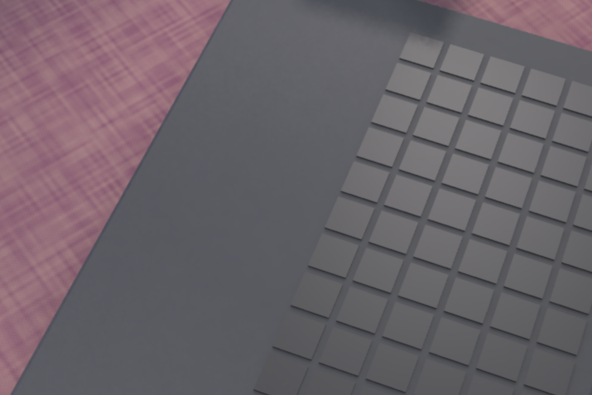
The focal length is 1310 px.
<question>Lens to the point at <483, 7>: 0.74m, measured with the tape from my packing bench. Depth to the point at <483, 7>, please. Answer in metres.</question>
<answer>0.74 metres</answer>
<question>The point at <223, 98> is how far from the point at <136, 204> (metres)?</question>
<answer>0.076 metres</answer>
